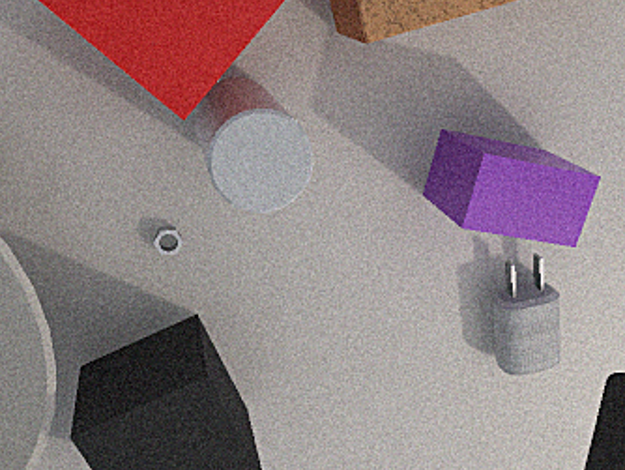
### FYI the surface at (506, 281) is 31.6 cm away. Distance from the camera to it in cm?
31.6

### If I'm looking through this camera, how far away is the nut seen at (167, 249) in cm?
28.5

